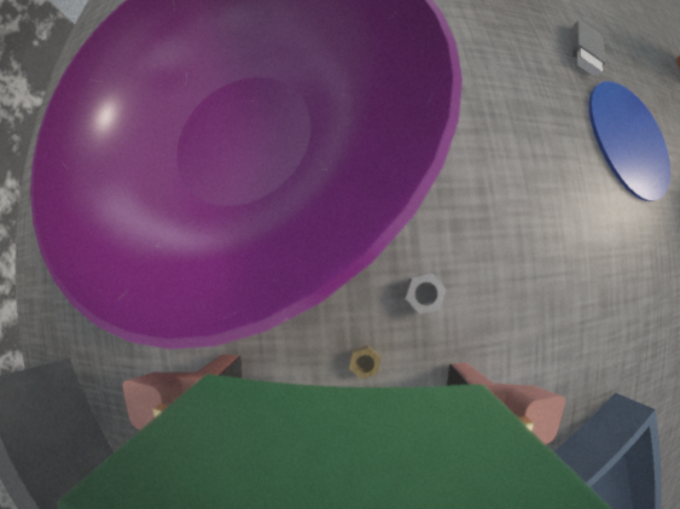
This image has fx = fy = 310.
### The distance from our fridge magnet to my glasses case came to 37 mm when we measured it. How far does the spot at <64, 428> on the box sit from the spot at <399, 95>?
257 mm

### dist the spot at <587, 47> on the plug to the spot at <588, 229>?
136 mm

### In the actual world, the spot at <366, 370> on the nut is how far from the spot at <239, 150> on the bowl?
122 mm

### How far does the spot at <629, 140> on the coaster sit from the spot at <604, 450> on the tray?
196 mm

